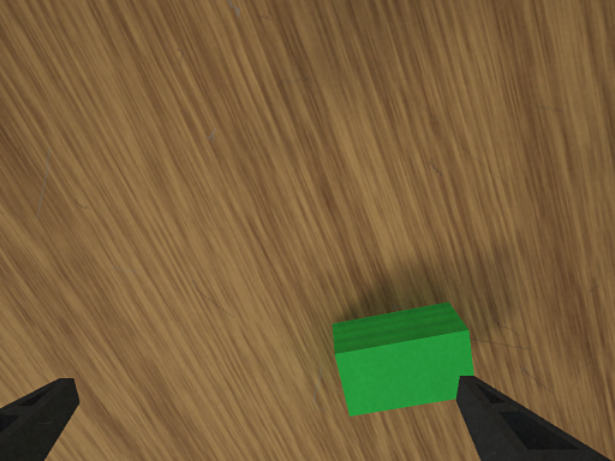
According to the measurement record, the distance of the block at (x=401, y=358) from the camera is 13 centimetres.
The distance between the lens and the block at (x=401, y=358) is 13 centimetres.
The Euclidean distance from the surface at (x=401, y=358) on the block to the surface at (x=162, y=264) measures 9.6 centimetres.
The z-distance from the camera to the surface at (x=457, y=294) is 14.4 centimetres.
